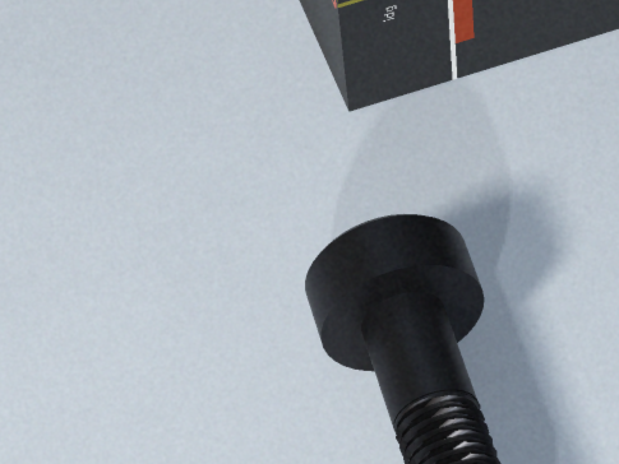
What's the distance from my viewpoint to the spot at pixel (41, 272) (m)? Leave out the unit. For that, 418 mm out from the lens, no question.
0.418
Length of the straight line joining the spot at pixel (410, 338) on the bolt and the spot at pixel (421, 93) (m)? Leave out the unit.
0.059
